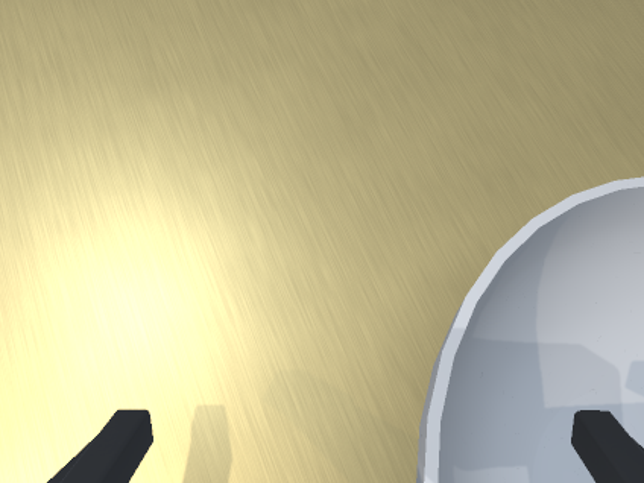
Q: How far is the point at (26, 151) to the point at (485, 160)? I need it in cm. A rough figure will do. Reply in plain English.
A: Around 18 centimetres, point to point.
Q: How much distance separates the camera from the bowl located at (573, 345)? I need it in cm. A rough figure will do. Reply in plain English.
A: The bowl located at (573, 345) sits about 18 centimetres away.
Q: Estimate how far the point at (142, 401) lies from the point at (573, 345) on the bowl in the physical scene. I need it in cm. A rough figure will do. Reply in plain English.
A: Estimated: 15 centimetres.
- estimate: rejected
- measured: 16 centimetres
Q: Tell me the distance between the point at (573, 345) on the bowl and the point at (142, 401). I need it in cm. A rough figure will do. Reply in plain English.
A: 16 centimetres, going by the figure you gave.
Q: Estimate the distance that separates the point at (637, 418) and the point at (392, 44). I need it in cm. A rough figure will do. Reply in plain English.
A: 20 centimetres
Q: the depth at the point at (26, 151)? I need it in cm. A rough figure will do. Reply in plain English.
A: The depth is 21 centimetres.
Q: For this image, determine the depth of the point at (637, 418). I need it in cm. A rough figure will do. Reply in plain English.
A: The camera is 19 centimetres from the point at (637, 418).
